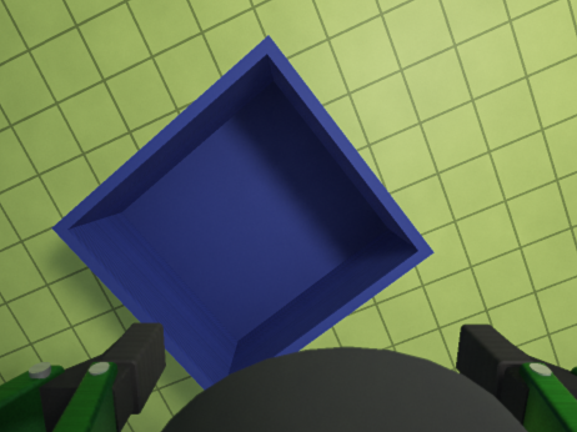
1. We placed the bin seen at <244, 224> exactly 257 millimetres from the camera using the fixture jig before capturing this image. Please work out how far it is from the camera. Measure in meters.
0.257 metres
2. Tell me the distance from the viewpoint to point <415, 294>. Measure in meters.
~0.268 metres
